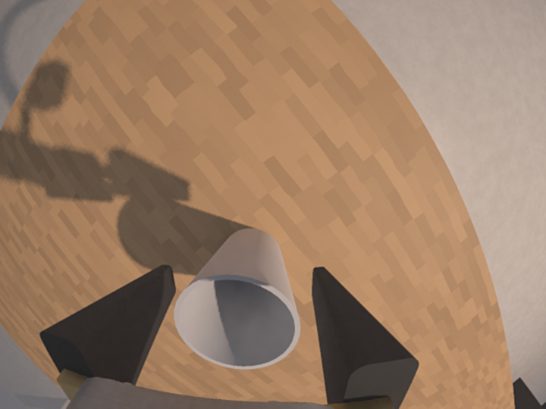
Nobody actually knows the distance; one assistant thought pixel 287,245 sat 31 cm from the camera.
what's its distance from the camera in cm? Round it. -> 23 cm
